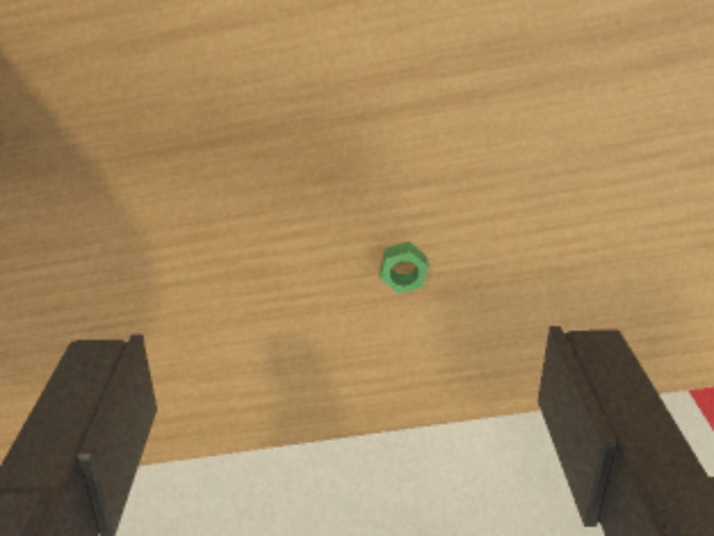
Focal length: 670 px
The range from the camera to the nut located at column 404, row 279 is 202 millimetres.
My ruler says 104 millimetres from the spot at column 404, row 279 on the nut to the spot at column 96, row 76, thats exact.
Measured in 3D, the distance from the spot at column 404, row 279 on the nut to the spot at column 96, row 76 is 104 millimetres.
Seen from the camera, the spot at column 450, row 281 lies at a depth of 207 millimetres.
